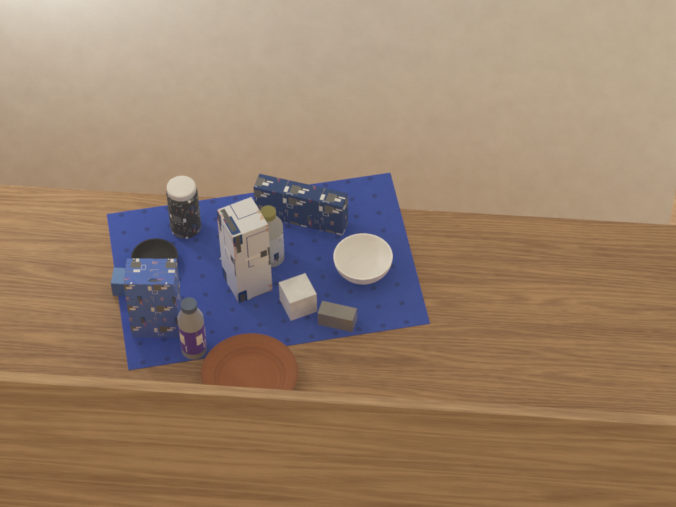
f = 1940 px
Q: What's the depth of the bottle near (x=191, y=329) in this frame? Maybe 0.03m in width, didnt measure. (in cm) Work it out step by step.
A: Real span ≈ 4.7 cm
Endpoints: (178, 330), (203, 326)
Span in the image = √((203 − 178)² + (330 − 326)²) = 25 px
Distance from the camera = focal length × real span / span in the image = 1940 × 4.7 / 25 = 364.7 cm
